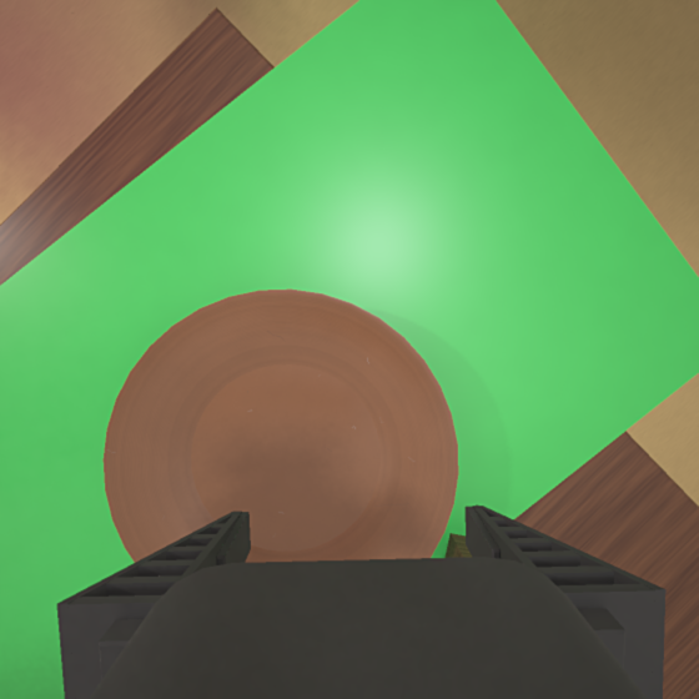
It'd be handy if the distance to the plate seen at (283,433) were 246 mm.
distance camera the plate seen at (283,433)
It's 224 mm away.
